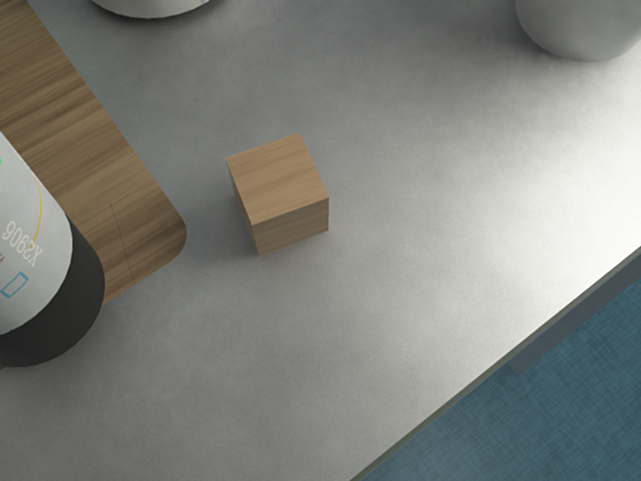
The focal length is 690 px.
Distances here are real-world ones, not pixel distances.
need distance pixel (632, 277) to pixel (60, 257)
65.3 cm
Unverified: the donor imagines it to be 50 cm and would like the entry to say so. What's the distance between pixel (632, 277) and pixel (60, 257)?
65.3 cm
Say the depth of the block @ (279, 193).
25.8 cm
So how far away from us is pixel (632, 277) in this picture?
73 cm
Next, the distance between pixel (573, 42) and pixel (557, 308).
12.1 cm
